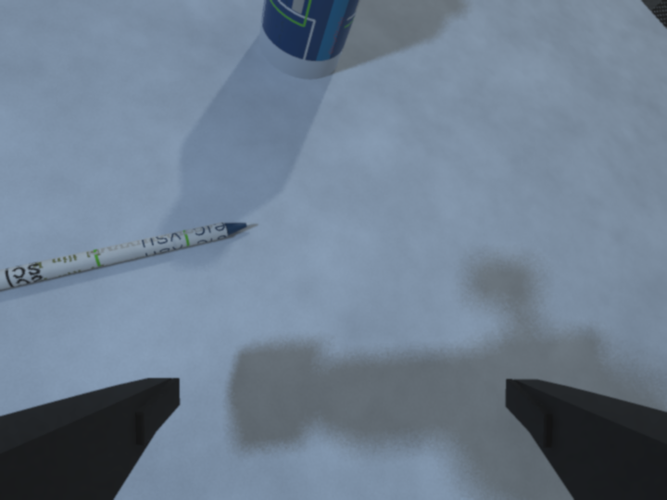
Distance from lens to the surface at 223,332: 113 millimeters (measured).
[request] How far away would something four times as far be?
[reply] 452 millimeters
